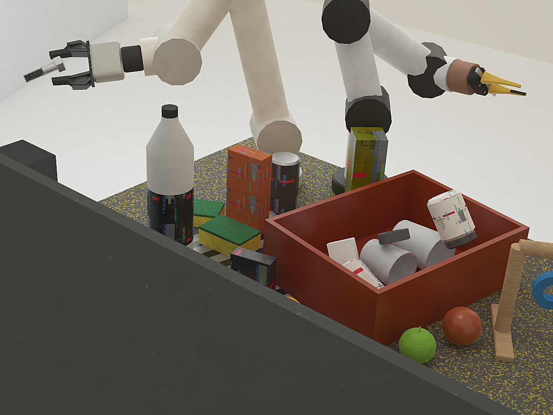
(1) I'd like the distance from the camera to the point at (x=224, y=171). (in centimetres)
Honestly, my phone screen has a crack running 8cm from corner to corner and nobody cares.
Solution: 207 centimetres.
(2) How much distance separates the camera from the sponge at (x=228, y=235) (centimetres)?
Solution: 171 centimetres.
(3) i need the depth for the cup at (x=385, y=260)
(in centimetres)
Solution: 161 centimetres.
